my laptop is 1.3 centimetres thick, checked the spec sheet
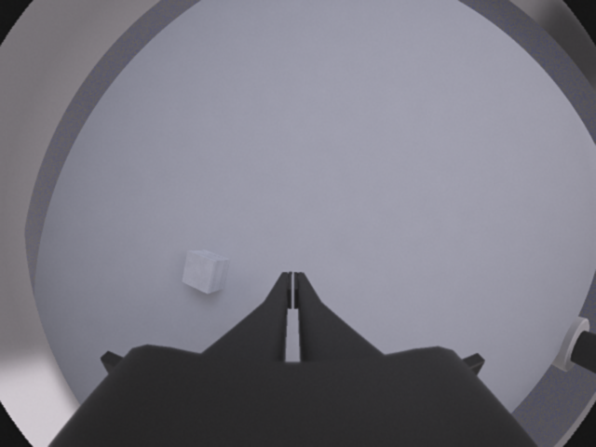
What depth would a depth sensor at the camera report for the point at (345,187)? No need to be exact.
18 centimetres.
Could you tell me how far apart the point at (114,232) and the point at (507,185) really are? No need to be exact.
50 centimetres.
